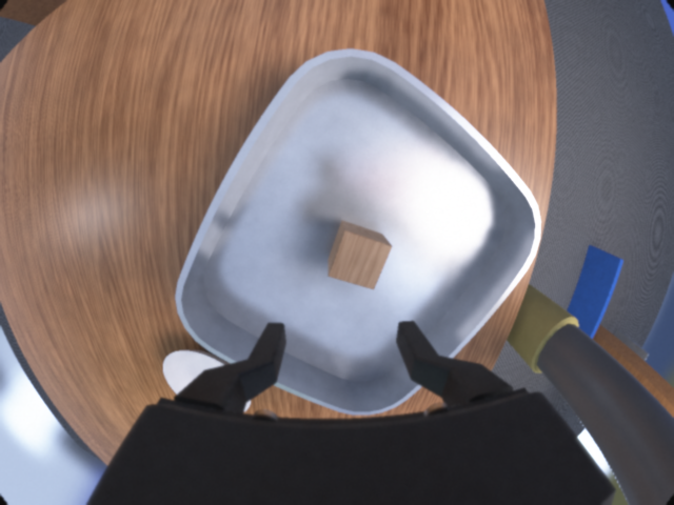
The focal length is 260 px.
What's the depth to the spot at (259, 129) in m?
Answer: It's about 0.129 m away.
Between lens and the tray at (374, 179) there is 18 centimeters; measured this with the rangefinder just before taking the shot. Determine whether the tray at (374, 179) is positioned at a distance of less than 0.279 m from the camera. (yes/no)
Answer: yes
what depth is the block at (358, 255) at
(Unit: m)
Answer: Depth: 0.163 m.
